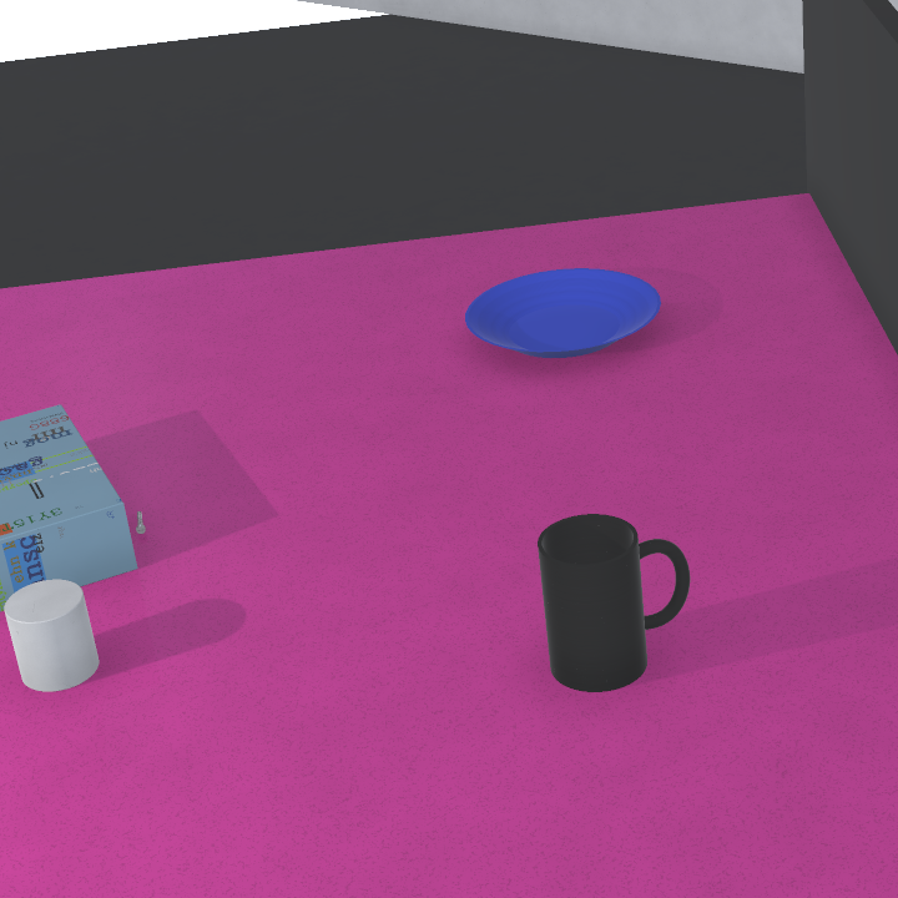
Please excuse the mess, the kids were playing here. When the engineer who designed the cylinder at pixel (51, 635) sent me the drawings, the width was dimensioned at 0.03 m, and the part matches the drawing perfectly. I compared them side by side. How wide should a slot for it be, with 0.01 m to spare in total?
0.04 m
